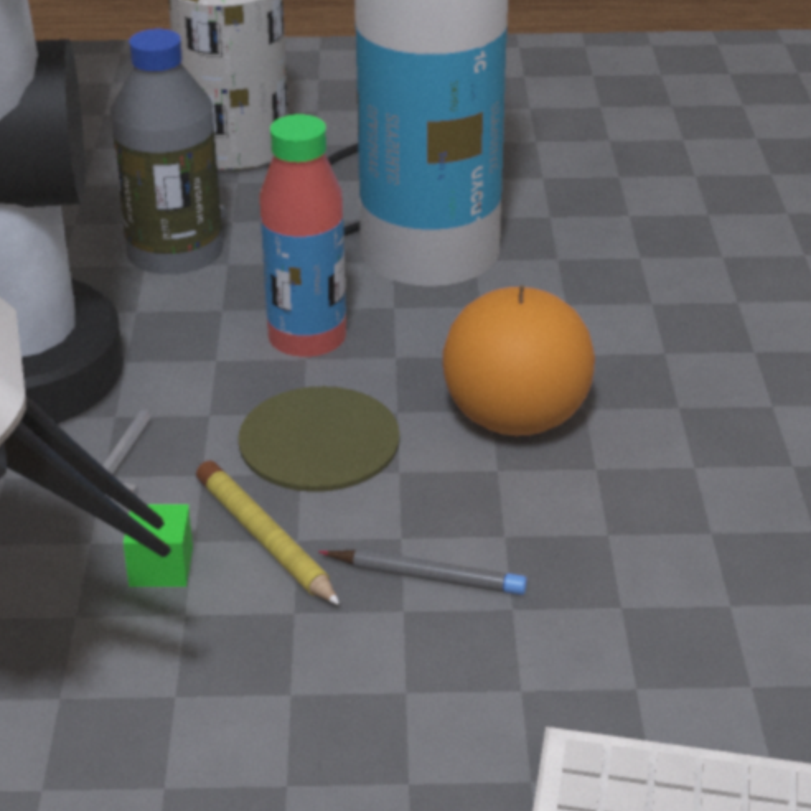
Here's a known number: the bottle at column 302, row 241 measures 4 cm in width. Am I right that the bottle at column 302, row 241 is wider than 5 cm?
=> no
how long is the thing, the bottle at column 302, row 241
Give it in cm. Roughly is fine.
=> 13 cm
